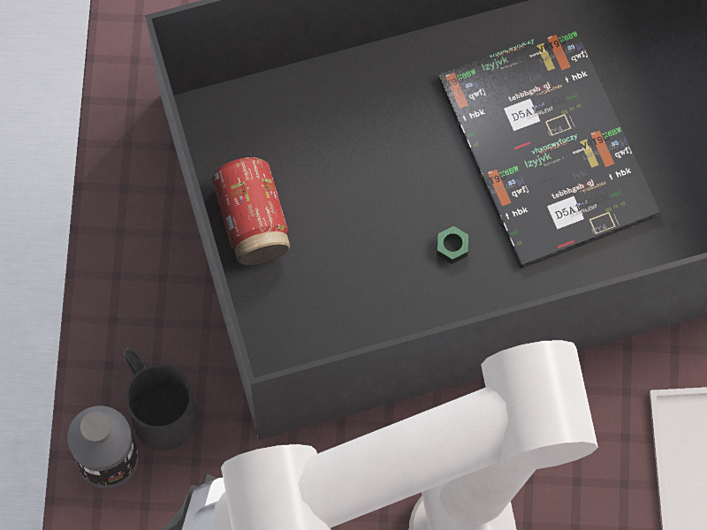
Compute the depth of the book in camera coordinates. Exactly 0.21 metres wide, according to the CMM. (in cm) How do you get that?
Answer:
Real size = 21.0 cm (given)
Edges: (480, 175), (615, 116)
Apparent size = √((615 - 480)² + (175 - 116)²) = 147 px
Focal length ≈ 2690 px
Depth = focal length · real size / apparent size = 2690 · 21.0 / 147 = 384.3 cm
